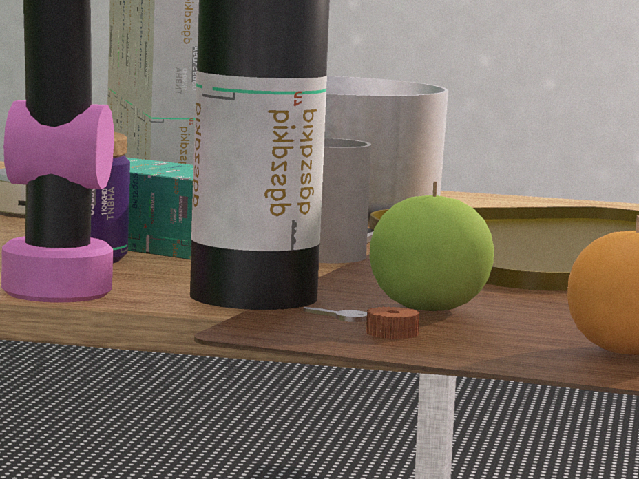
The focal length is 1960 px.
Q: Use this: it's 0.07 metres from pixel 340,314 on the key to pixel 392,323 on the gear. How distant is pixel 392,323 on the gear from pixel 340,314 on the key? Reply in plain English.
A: Straight line: 0.07 metres.
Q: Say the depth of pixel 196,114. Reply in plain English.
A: The depth is 1.48 metres.
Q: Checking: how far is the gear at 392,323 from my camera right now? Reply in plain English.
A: That's 1.38 metres.
